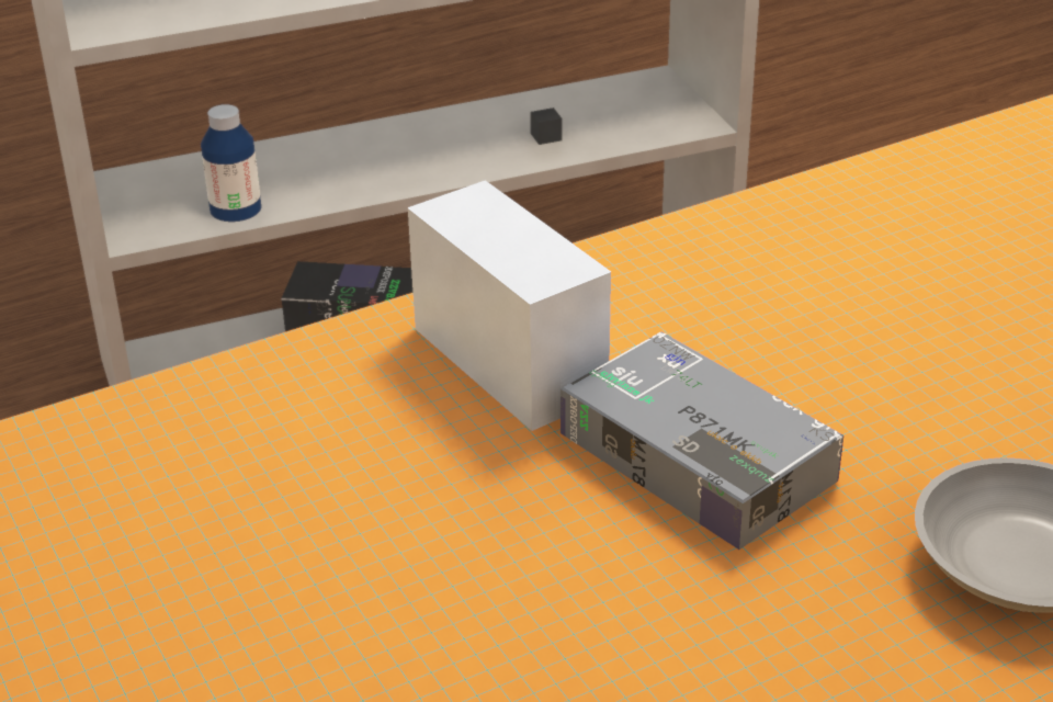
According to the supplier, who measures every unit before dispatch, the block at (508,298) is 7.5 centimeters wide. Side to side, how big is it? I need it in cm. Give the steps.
Real size = 7.5 cm (from the question)
No estimate is needed, so the answer is 7.5 cm.
